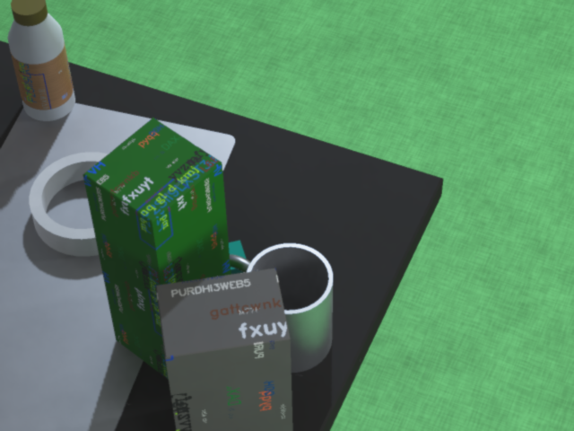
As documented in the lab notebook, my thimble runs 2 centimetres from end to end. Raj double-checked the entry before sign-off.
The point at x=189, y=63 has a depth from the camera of 227 centimetres.
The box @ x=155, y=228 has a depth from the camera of 96 centimetres.
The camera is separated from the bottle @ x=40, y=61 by 124 centimetres.
